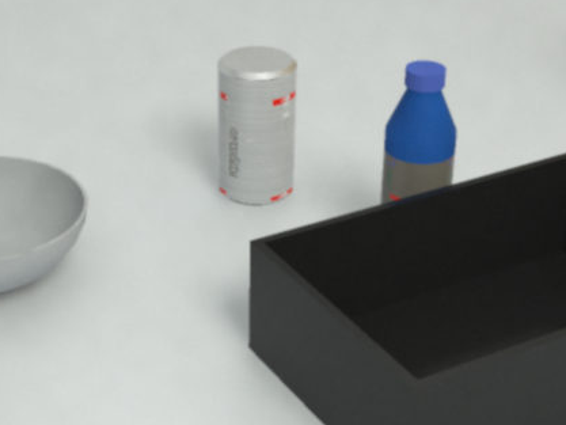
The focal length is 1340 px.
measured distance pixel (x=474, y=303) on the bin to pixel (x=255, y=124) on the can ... 23.4 cm
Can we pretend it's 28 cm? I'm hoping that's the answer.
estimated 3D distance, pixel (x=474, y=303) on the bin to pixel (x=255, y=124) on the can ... 23.4 cm
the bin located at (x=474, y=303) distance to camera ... 100.9 cm
